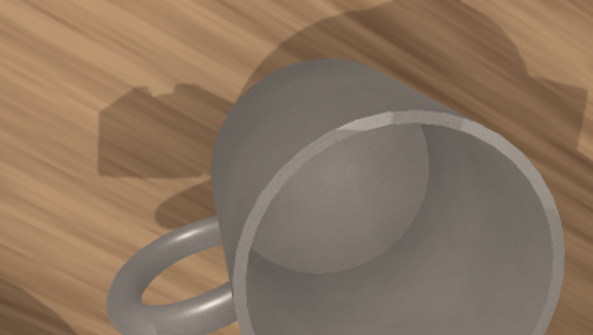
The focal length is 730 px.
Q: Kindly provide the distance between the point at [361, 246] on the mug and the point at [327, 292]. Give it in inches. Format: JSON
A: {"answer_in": 1}
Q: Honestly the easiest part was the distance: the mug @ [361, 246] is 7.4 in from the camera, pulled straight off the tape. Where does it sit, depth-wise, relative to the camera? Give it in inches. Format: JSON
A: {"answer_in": 7.4}
